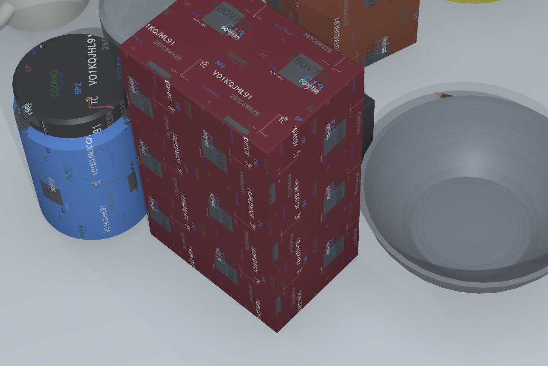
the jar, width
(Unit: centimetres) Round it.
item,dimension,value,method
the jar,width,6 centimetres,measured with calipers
6 centimetres.
